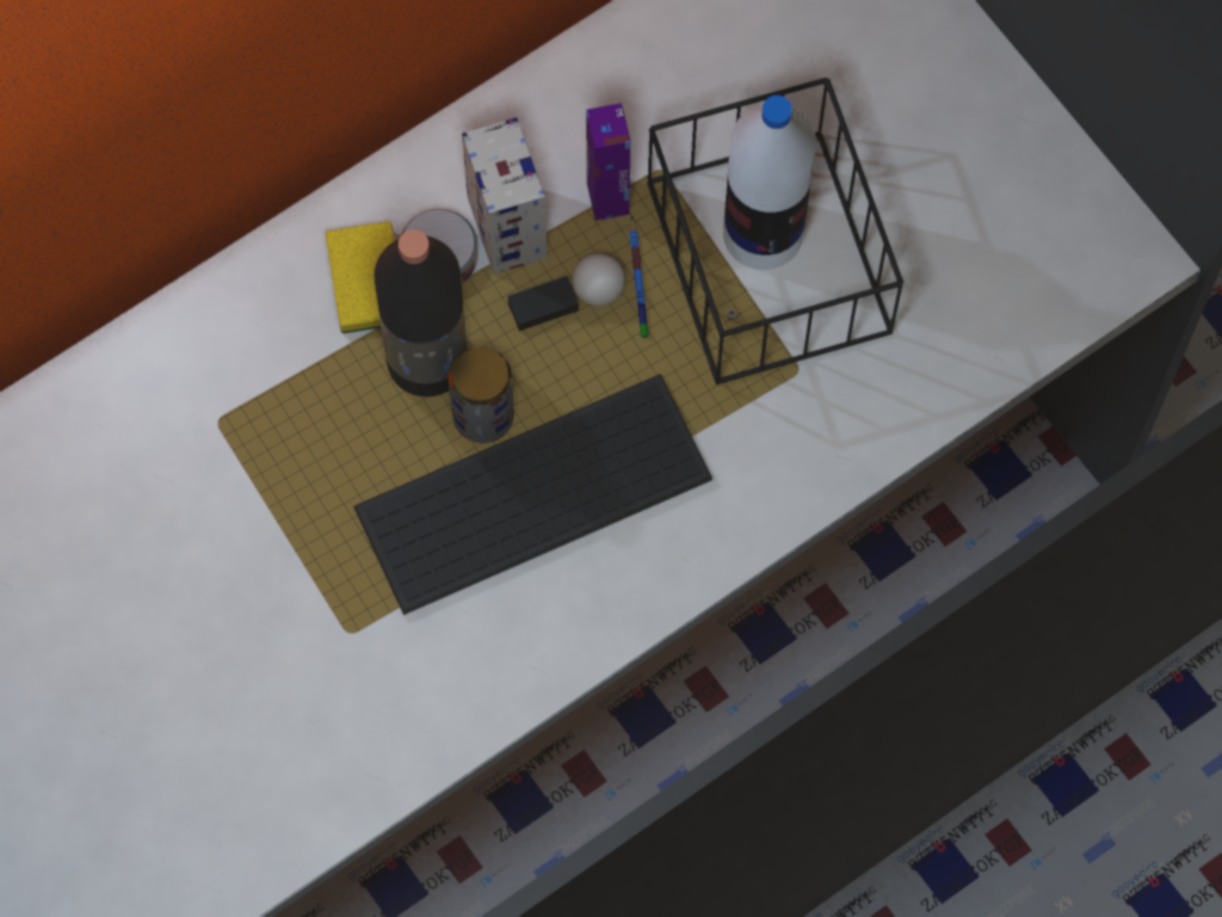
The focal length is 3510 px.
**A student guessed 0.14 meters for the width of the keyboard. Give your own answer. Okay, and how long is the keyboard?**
0.35 meters

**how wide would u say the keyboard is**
0.13 meters

